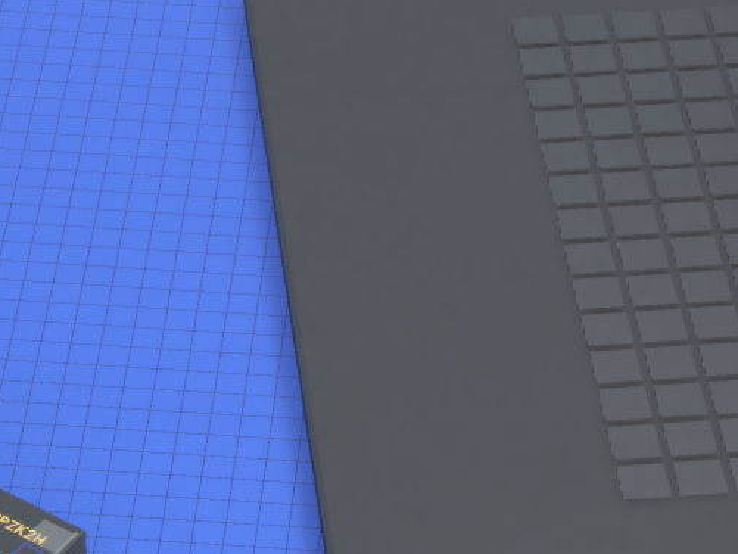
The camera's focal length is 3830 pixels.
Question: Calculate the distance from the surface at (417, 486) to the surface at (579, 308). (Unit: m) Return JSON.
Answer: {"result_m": 0.11}

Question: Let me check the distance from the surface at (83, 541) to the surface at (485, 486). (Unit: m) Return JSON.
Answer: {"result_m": 0.14}

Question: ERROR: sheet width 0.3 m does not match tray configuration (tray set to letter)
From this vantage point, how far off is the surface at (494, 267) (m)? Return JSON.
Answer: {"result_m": 1.34}

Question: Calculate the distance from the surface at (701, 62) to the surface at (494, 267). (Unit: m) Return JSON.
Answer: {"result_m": 0.14}

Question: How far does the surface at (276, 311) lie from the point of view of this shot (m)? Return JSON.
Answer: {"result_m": 1.34}

